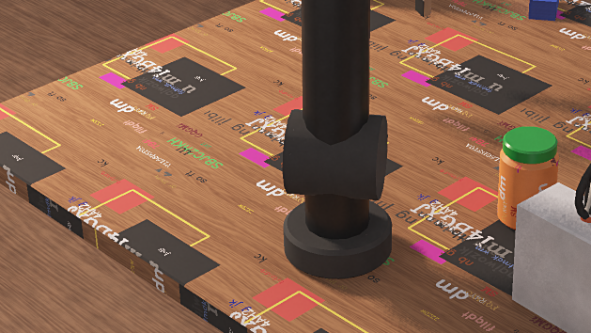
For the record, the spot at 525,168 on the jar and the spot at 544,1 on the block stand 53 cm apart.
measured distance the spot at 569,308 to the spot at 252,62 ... 67 cm.
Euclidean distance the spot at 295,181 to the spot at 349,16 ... 18 cm.
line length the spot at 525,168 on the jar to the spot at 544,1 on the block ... 53 cm.
